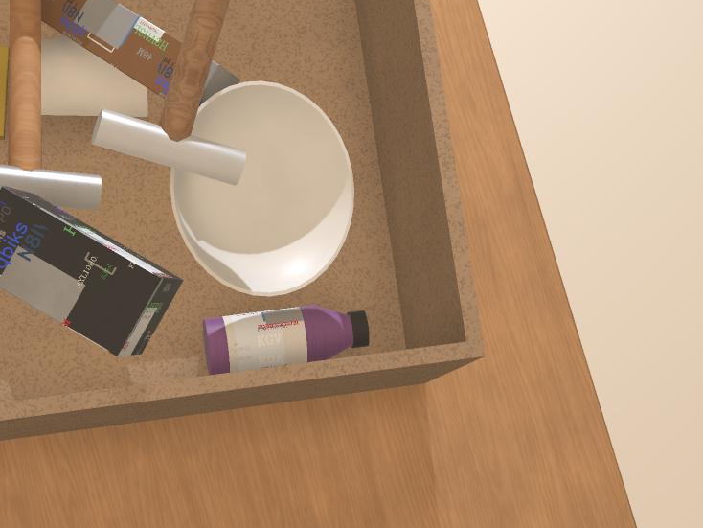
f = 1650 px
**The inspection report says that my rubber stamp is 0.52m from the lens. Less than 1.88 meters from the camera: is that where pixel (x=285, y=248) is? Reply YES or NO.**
YES.

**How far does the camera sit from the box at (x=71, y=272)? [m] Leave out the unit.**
1.139

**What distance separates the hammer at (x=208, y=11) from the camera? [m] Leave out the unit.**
1.2

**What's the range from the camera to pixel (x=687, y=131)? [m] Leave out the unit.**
2.137

